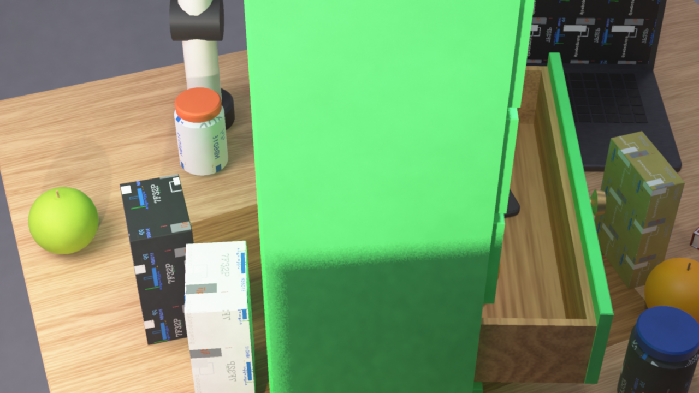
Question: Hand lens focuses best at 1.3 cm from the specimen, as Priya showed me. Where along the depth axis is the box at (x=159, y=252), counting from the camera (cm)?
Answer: roughly 119.3 cm

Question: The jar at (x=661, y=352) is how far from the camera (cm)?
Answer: roughly 113.8 cm

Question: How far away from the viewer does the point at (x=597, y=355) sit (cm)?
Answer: roughly 106.6 cm

